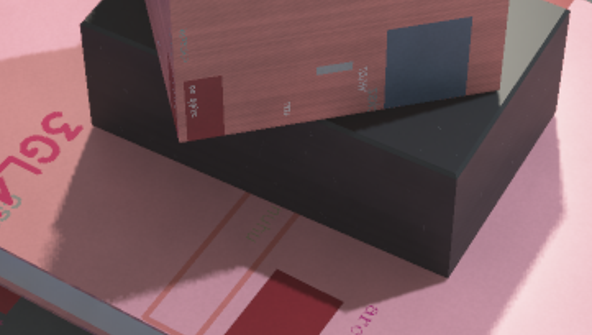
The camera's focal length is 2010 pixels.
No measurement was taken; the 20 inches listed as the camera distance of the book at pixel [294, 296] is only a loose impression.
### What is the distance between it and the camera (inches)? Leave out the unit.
16.8

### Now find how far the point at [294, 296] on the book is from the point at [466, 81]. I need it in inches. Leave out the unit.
2.3

